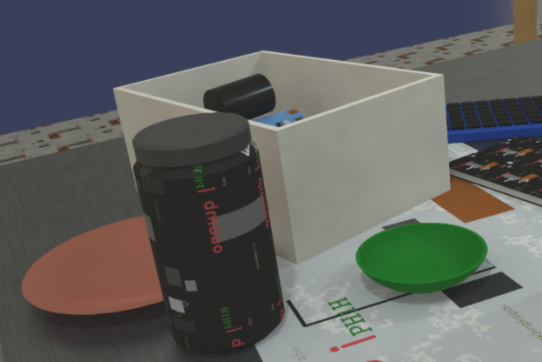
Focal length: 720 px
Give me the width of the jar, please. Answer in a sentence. The width across the jar works out to 8 cm.
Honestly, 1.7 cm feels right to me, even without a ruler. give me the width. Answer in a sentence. The physical width of the jar comes out to 8 cm.
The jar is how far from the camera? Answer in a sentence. The jar is at a depth of 46.6 cm.
